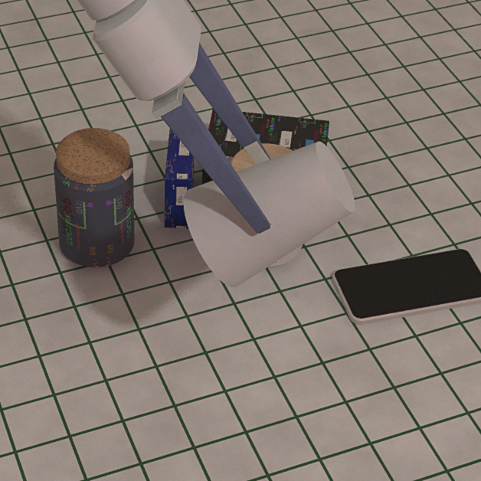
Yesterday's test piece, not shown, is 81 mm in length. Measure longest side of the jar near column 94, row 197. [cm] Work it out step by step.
Distance ≈ 127.0 cm
Edges: (92, 128), (96, 266)
Size in pixels = √((96 − 92)² + (266 − 128)²) = 138 px
Focal length ≈ 1260 px
Real size = distance × size in pixels / focal length = 127.0 × 138 / 1260 = 13.9 cm
